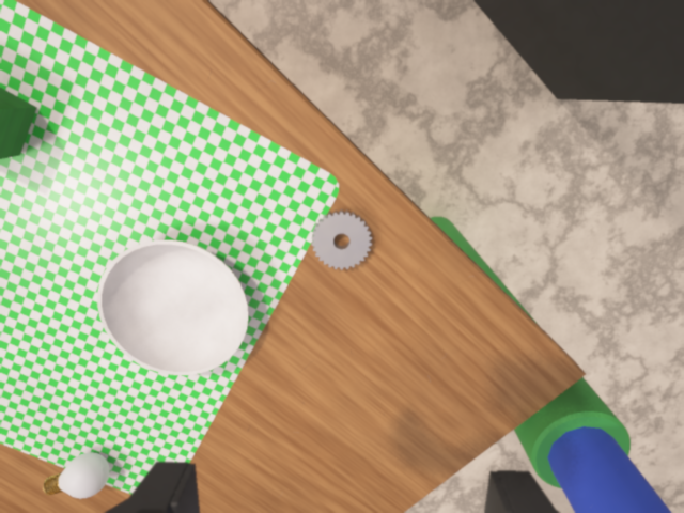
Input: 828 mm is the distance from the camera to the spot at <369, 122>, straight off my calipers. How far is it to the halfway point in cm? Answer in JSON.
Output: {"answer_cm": 41.4}
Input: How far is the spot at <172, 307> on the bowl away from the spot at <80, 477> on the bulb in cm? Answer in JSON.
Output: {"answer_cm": 15.1}
